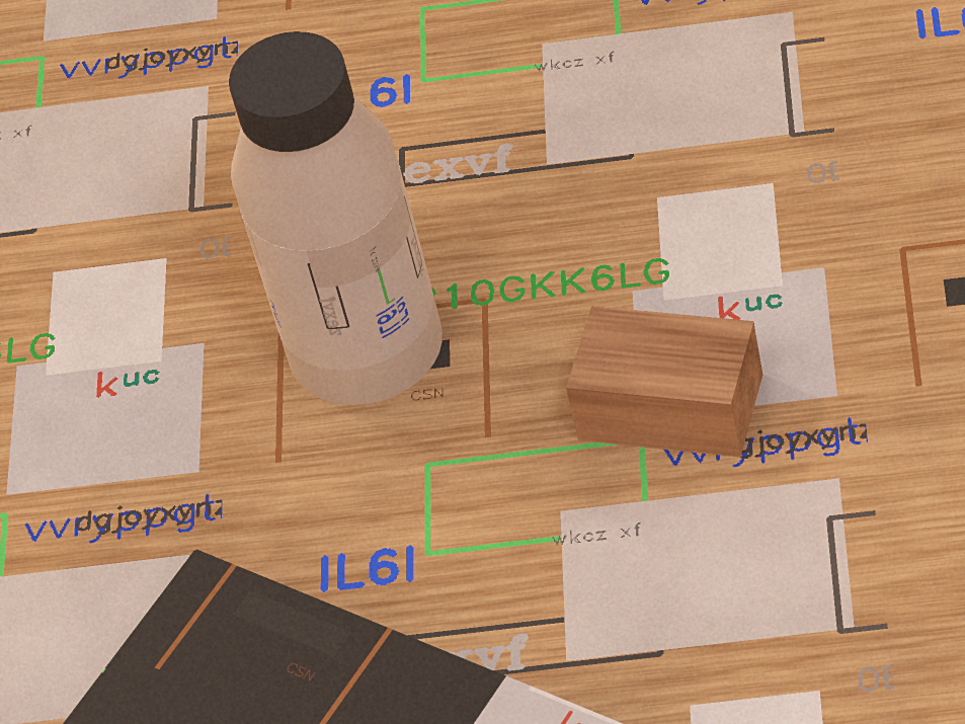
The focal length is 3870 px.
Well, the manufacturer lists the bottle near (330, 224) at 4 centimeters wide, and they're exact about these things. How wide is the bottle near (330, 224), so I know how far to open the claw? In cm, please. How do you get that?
Physical size ≈ 4.0 cm (your figure)
No estimate is needed, so the answer is 4.0 cm.
